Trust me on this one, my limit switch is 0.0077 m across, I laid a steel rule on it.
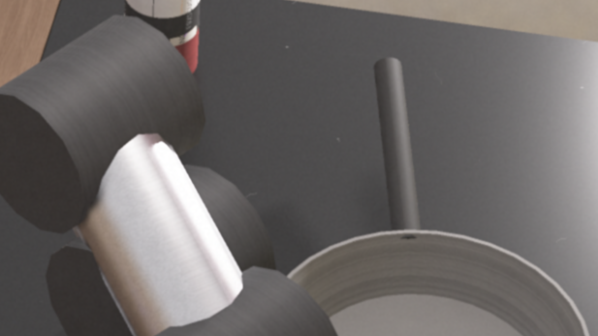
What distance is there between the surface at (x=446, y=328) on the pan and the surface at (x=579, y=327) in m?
0.1 m
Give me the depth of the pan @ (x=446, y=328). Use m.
2.41 m
